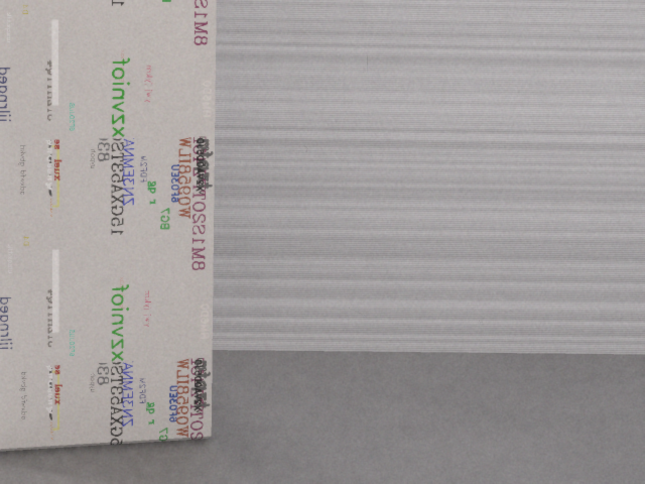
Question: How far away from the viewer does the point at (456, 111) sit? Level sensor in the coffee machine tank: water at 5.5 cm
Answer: approx. 60.2 cm

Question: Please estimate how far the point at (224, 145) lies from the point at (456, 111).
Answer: approx. 6.5 cm

